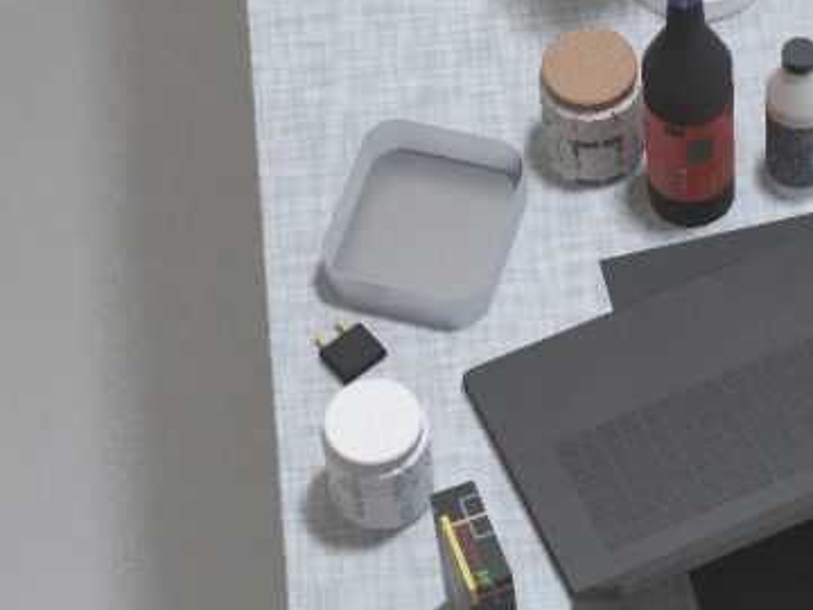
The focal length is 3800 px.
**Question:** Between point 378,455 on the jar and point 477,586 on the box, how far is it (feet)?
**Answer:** 0.6

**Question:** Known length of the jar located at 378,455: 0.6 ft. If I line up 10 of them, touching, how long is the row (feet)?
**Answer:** 6

